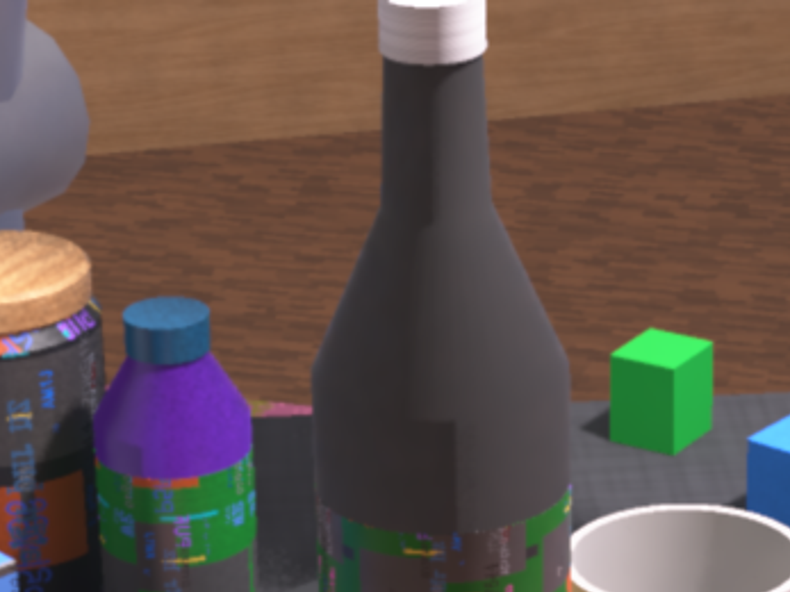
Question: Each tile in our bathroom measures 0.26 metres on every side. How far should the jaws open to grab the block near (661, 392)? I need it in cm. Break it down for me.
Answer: Distance from the camera: about 151.0 cm
Opposite edges: (611, 391), (711, 391)
Size in the image = 711 - 611 = 100 px
Focal length: about 3820 px
Physical size = distance from the camera * size in the image / focal length = 151.0 * 100 / 3820 = 4.0 cm
